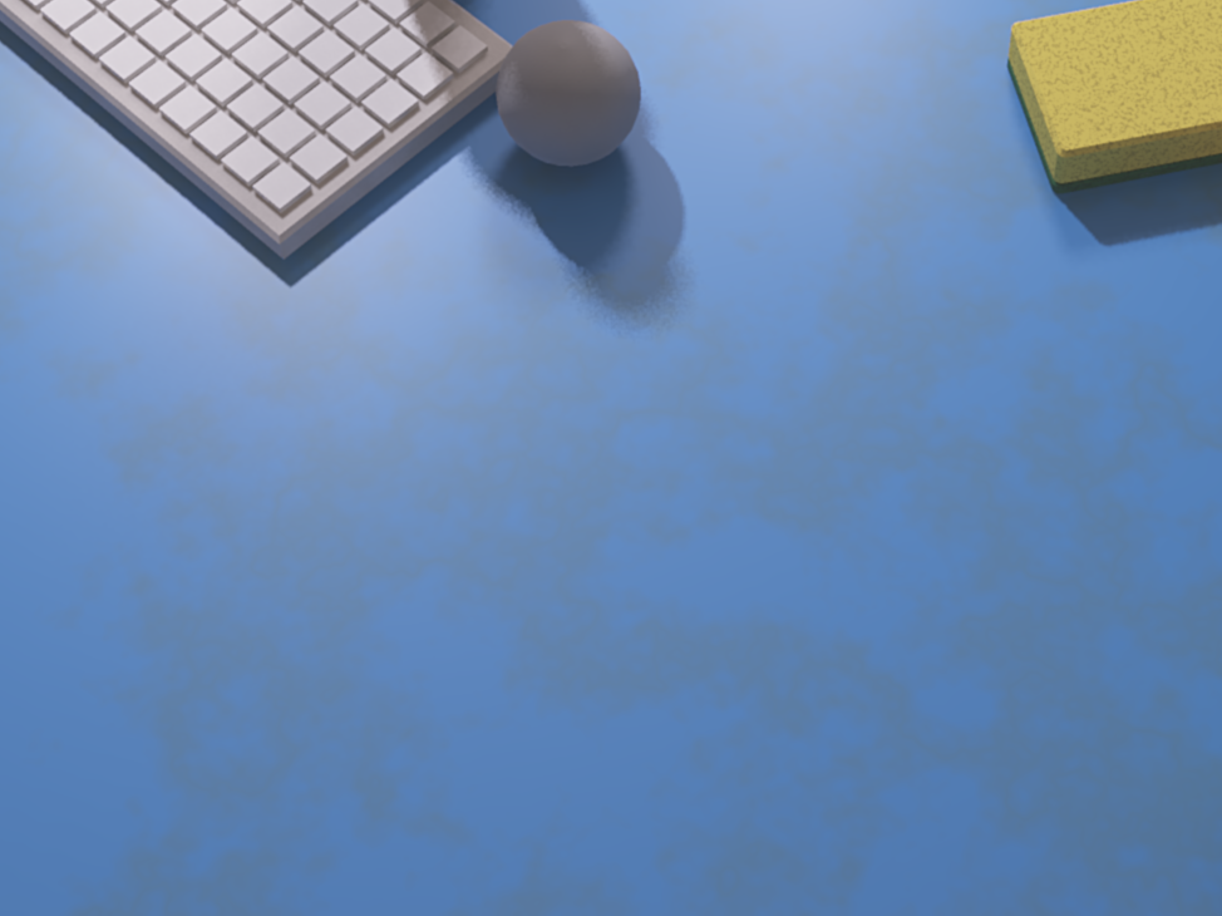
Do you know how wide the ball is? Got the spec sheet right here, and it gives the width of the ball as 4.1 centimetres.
Measured across, the ball comes to 4.1 centimetres.
